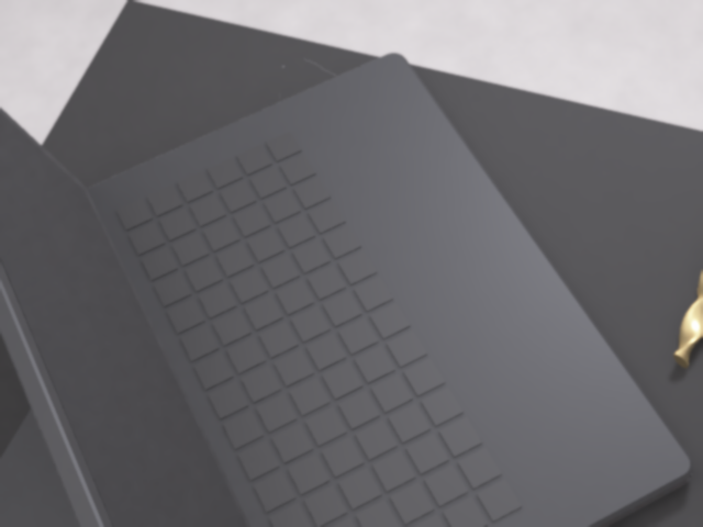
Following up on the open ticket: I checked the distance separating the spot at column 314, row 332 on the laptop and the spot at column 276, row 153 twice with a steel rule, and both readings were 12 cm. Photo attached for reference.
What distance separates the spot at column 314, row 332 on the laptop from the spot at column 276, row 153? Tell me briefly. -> It comes to 12 cm.
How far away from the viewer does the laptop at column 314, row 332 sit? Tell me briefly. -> 65.3 cm from the camera.
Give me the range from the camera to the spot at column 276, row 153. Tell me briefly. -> 71.5 cm.
